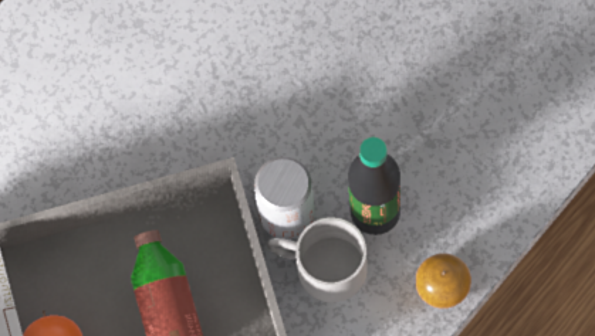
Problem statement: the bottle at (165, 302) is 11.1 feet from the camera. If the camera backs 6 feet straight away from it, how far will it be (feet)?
17.1 feet.
